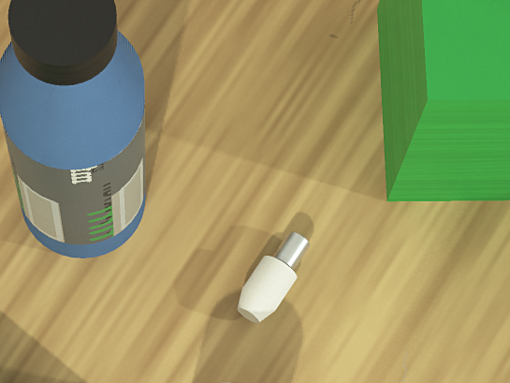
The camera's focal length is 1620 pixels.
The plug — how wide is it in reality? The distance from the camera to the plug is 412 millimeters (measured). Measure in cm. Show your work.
Distance = 41.2 cm (from the question)
Endpoints: (258, 265), (290, 286)
Span in pixels = sqrt((290 - 258)^2 + (286 - 265)^2) = 38 px
True span = distance * span in pixels / focal length = 41.2 * 38 / 1620 = 1.0 cm
